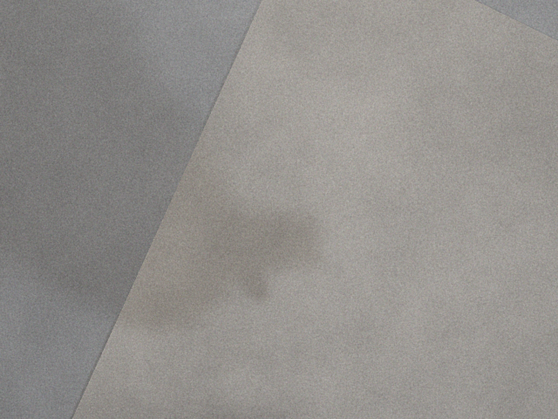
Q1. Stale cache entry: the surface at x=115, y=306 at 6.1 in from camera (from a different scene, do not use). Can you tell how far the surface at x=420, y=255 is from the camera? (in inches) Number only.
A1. 6.9

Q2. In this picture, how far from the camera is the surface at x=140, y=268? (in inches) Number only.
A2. 7.2

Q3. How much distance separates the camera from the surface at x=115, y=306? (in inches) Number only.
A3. 7.4

